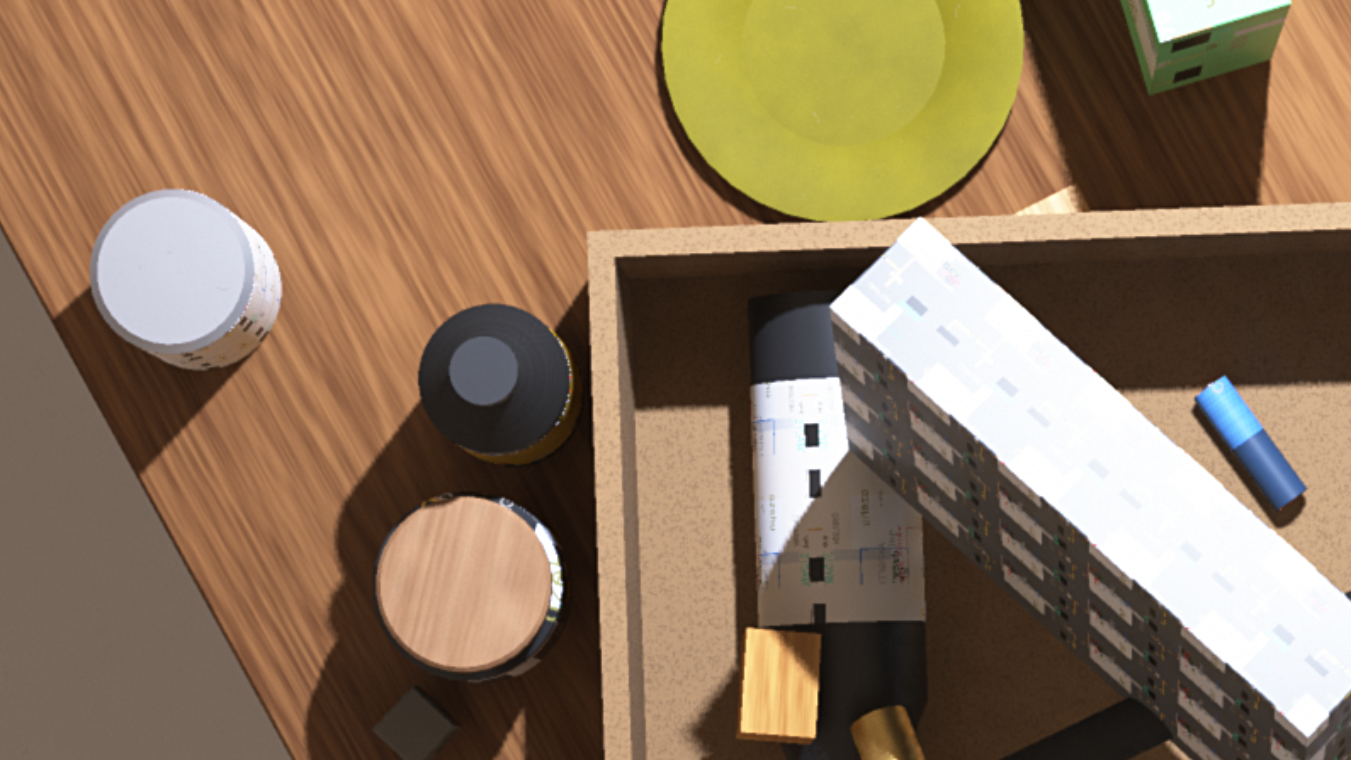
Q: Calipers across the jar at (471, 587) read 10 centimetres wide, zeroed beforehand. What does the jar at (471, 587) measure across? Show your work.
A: Actual size = 10.0 cm, as given
No estimate is needed, so the answer is 10.0 cm.
